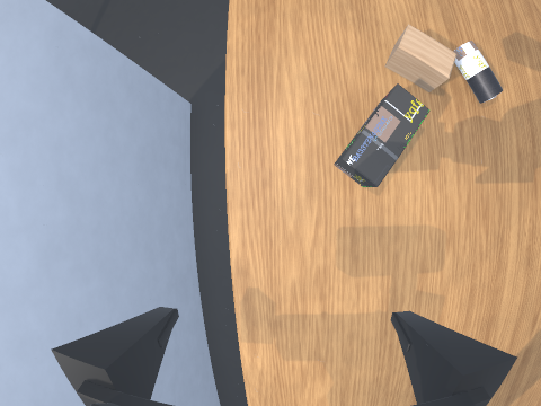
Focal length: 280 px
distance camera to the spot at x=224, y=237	102 cm.
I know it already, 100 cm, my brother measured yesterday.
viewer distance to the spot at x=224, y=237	100 cm.
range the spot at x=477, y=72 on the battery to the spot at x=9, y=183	56 cm.
